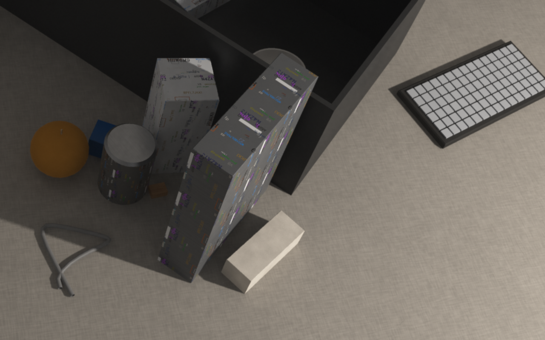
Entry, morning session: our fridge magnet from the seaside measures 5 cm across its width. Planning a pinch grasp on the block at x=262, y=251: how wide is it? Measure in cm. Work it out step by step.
Depth ≈ 125.7 cm
Edge pixels: (250, 238), (275, 264)
Size in the image = √((275 − 250)² + (264 − 238)²) = 36 px
Focal length ≈ 870 px
Physical size = depth × size in the image ÷ focal length = 125.7 × 36 ÷ 870 = 5.2 cm
